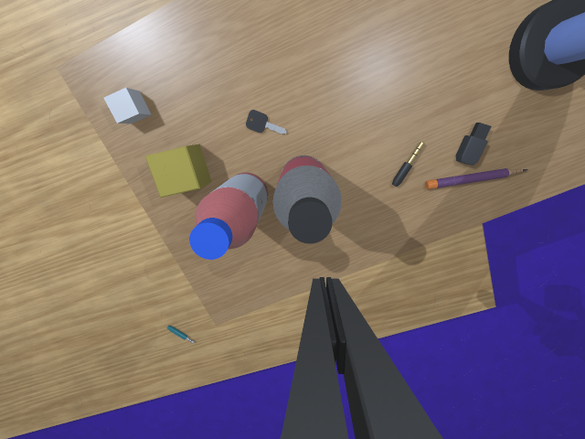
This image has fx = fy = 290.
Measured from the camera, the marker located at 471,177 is 36 cm away.
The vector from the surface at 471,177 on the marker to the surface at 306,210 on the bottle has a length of 28 cm.
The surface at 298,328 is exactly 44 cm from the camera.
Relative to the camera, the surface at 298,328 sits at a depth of 44 cm.
